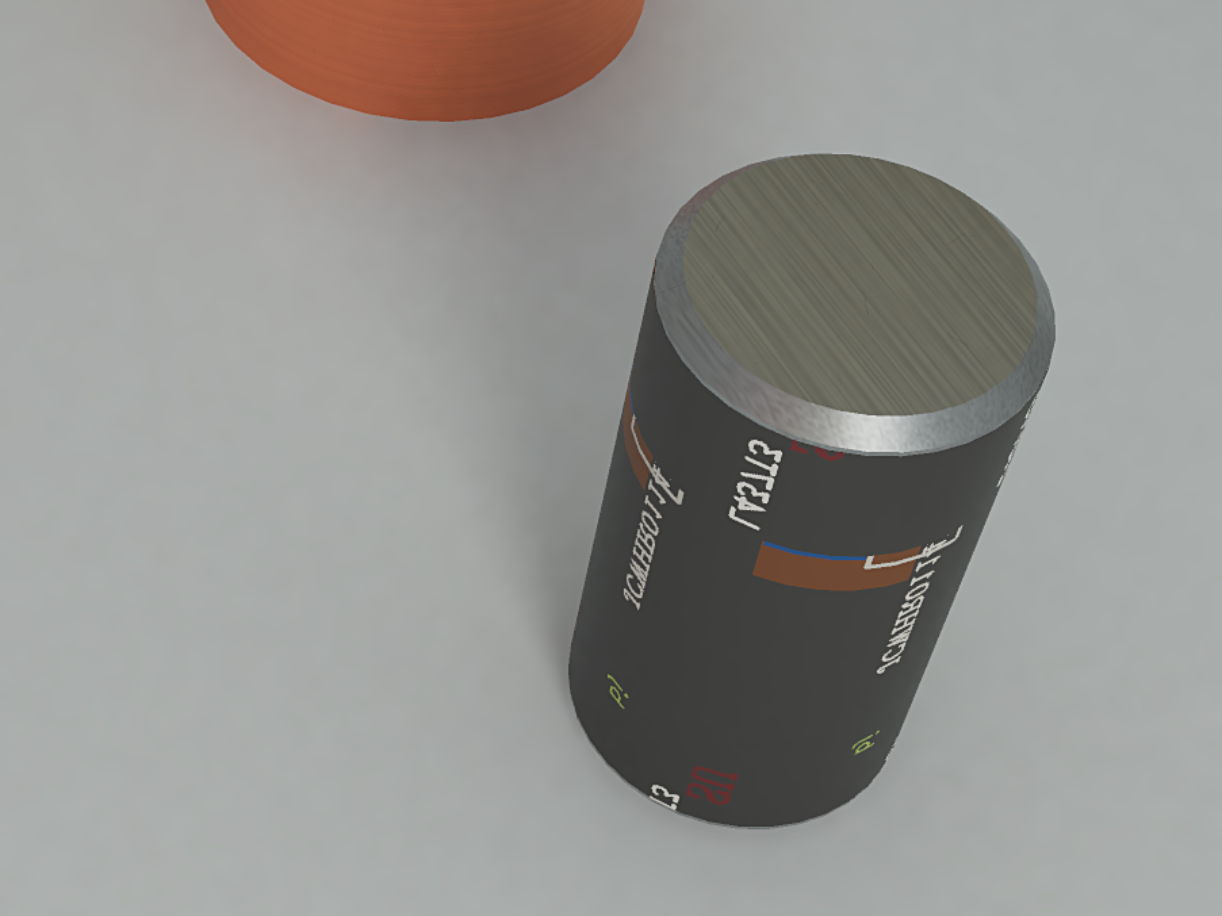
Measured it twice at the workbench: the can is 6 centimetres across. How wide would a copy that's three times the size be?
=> 18 centimetres
